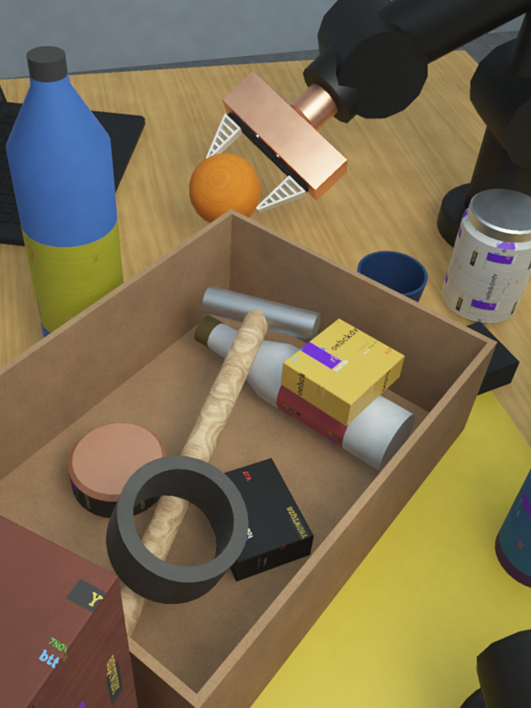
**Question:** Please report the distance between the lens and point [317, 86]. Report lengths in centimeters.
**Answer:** That's 88 cm.

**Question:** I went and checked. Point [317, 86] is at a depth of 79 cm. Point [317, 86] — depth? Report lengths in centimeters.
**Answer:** It's 79 cm, as stated.

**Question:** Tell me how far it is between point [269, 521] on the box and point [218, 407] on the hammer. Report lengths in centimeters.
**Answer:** It comes to 10 cm.

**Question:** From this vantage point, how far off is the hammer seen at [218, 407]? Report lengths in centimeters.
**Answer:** It's 61 cm away.

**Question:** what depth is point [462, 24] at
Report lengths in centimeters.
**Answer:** 73 cm.

